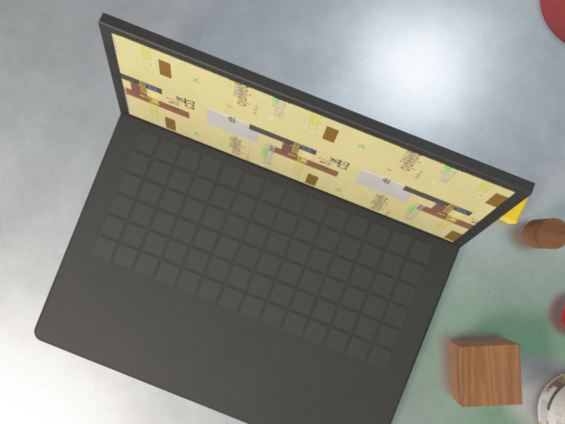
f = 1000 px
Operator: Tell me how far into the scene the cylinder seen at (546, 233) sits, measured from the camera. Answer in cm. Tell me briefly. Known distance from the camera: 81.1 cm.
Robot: Using the given value, 81.1 cm.
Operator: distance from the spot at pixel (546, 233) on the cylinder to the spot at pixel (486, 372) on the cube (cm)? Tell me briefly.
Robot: Straight line: 12.2 cm.
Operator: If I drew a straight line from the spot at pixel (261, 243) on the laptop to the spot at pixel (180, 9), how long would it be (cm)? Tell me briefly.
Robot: I get 21.6 cm.
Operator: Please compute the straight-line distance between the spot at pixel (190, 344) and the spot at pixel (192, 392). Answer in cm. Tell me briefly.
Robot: I get 4.1 cm.
